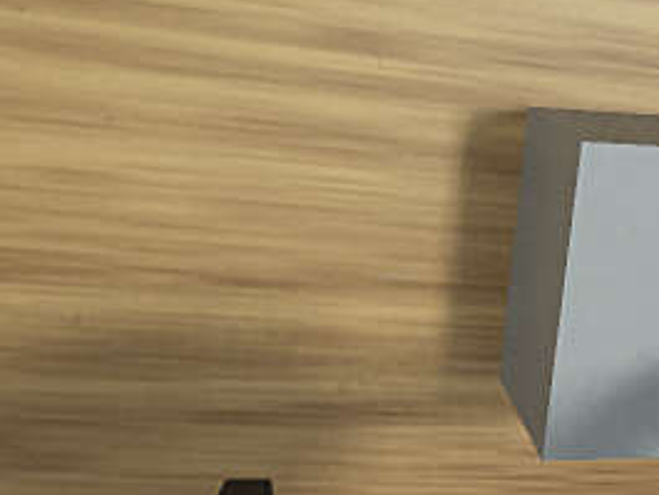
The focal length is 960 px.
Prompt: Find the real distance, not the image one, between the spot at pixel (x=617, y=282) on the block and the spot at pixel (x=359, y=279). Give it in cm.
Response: About 5.8 cm

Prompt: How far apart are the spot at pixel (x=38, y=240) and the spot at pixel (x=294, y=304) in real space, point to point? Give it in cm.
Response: About 5.1 cm

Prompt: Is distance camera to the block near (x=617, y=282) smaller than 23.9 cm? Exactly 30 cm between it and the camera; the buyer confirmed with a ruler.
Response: No

